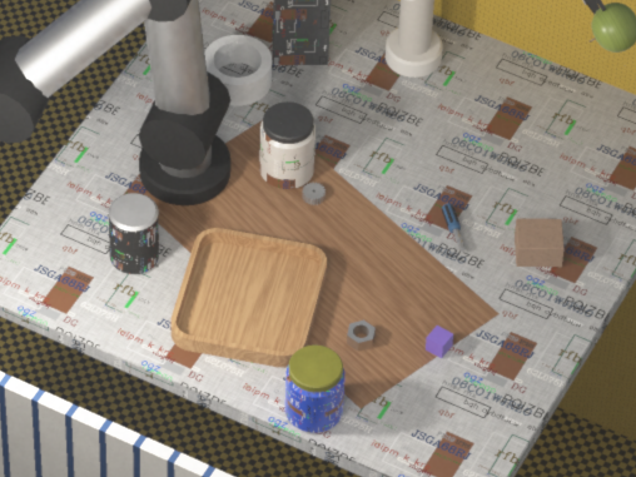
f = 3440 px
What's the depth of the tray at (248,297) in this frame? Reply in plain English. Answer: I'd say 5.16 metres.
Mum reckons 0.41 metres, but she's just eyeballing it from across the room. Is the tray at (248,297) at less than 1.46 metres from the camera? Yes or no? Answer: No.
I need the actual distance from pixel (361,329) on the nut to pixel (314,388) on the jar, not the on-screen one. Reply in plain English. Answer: Roughly 0.22 metres in a straight line.
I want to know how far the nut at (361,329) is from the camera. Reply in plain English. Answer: The camera is 5.11 metres from the nut at (361,329).
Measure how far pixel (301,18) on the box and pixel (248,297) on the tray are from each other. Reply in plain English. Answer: 0.5 metres or so.
